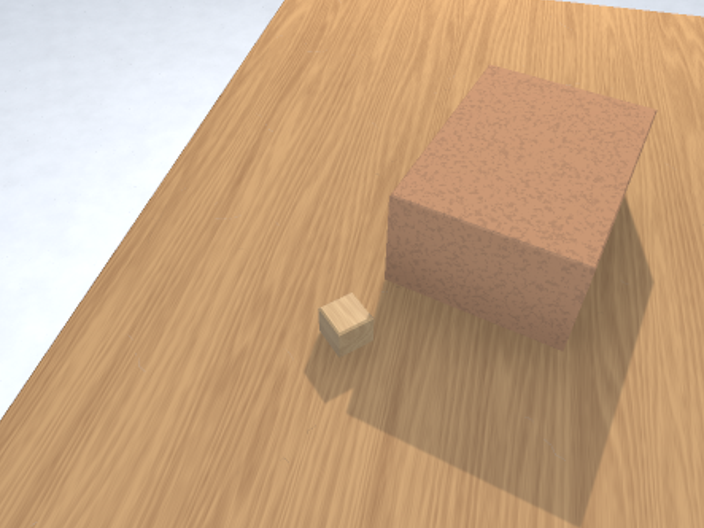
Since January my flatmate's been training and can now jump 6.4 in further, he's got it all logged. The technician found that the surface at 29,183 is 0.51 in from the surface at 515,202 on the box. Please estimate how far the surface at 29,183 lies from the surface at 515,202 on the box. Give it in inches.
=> About 49.5 in, going by the photo. Is 0.51 in a typo?
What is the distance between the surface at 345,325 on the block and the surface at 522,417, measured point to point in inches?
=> 3.3 in
